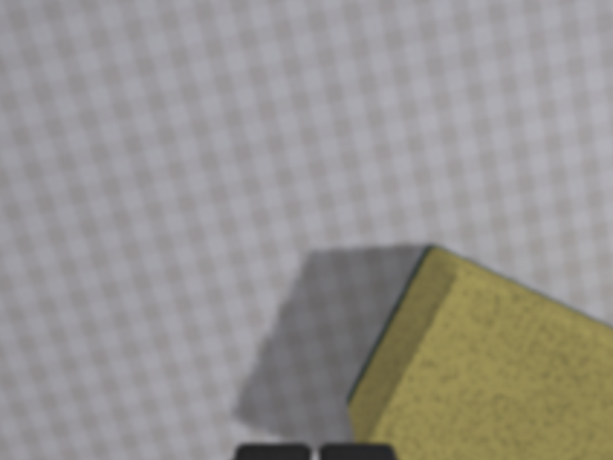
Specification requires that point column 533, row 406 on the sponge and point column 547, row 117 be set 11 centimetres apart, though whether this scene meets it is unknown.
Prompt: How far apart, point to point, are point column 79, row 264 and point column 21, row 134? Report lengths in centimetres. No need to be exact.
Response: 5 centimetres

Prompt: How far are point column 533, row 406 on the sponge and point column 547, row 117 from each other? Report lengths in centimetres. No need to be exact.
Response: 10 centimetres

